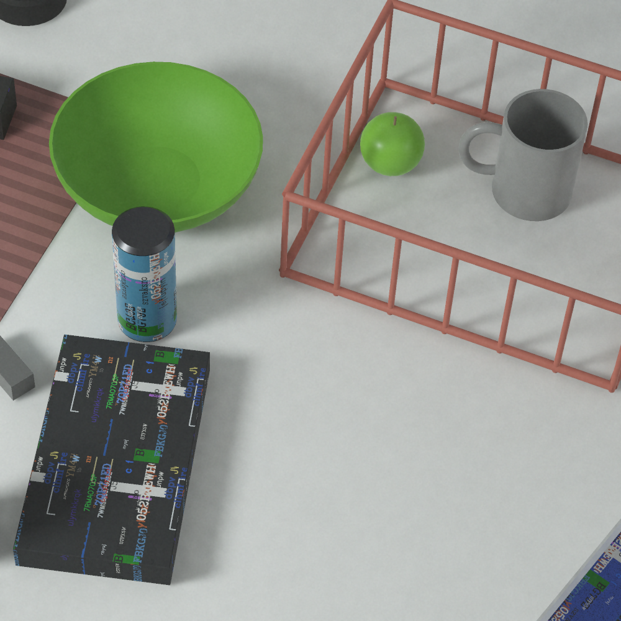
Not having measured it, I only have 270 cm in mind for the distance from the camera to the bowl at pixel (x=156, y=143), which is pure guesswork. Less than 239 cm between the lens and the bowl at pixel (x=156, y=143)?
yes
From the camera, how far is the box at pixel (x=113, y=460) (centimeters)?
172
